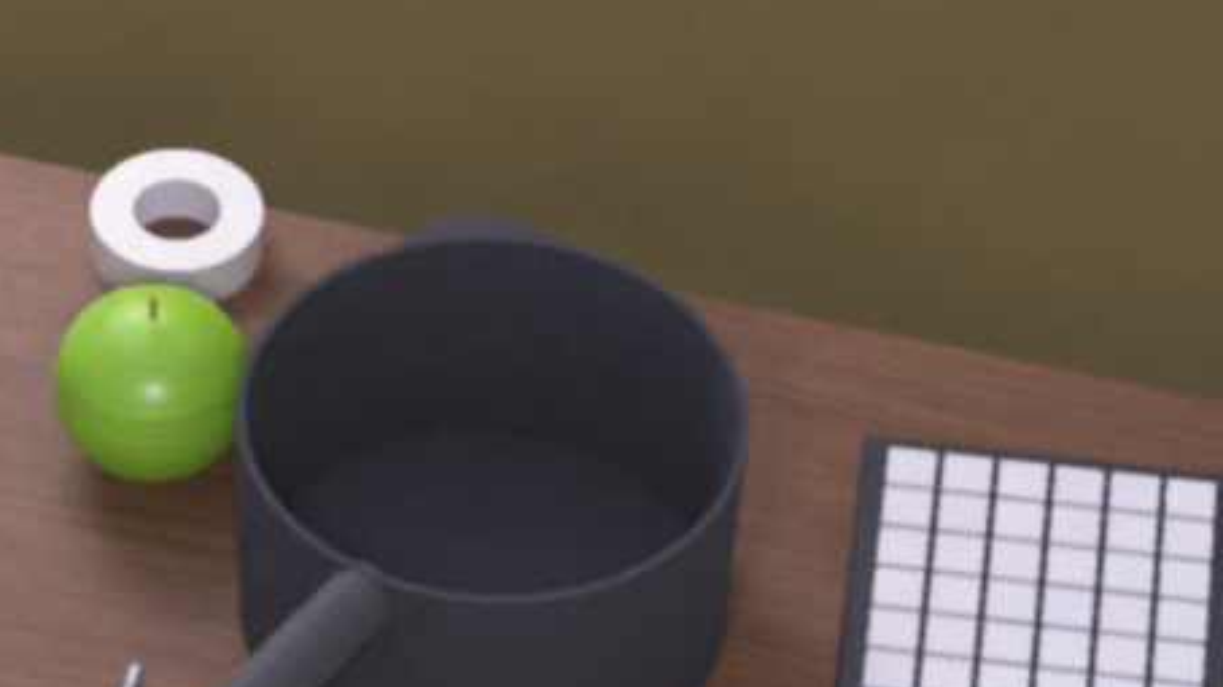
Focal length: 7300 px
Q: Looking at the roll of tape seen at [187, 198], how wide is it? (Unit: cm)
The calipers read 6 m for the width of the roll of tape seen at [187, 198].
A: About 6cm, going by the photo. Is 6 m a typo?
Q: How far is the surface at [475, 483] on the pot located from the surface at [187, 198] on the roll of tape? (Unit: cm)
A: roughly 17cm
